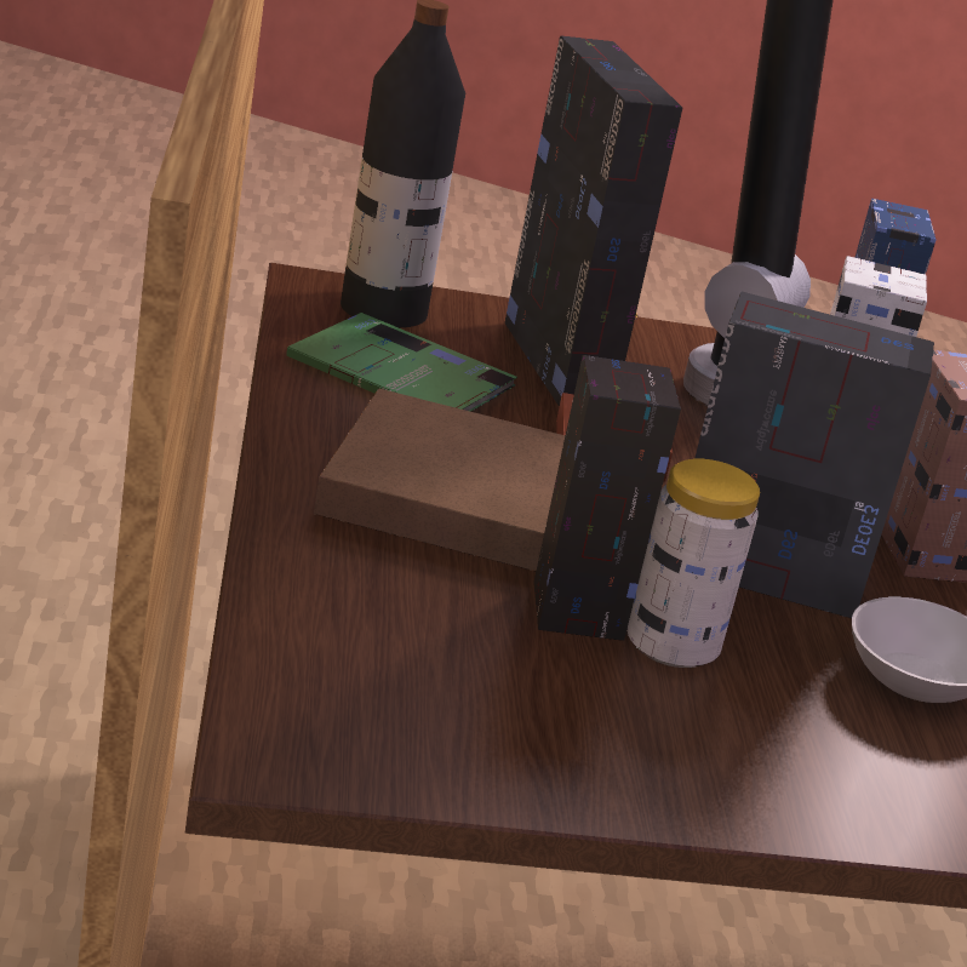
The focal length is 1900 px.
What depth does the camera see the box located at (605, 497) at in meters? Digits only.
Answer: 1.38
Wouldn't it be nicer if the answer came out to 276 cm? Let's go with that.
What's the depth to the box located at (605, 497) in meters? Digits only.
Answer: 1.38
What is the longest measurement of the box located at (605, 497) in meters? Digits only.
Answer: 0.21
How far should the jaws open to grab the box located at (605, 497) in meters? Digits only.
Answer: 0.08
